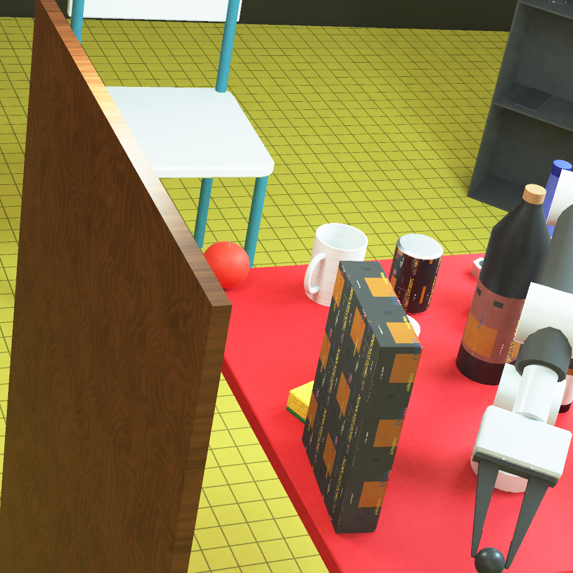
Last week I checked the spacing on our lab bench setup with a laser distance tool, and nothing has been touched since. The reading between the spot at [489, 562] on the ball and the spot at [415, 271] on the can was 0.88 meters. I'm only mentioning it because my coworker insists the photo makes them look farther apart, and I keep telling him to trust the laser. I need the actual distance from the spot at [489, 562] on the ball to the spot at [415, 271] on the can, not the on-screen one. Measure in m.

0.88 meters

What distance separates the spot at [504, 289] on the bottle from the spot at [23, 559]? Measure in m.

1.08 meters

